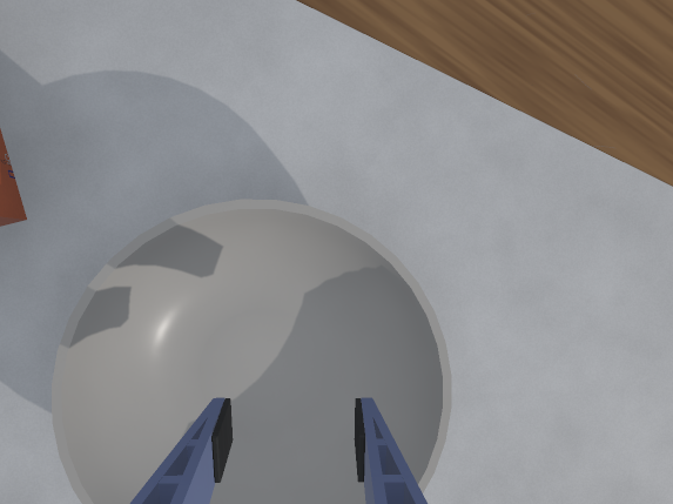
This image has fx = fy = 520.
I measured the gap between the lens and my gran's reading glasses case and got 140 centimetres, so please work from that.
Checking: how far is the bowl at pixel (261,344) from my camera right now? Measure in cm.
20.2
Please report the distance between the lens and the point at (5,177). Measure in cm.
18.9
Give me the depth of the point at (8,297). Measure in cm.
19.7
